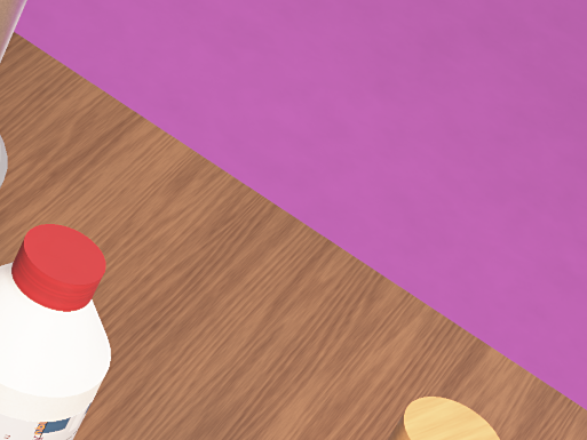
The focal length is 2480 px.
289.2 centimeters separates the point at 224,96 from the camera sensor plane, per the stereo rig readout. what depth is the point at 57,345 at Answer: around 84.7 centimeters
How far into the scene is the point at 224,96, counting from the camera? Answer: 289.2 centimeters
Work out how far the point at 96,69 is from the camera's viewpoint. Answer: around 282.8 centimeters
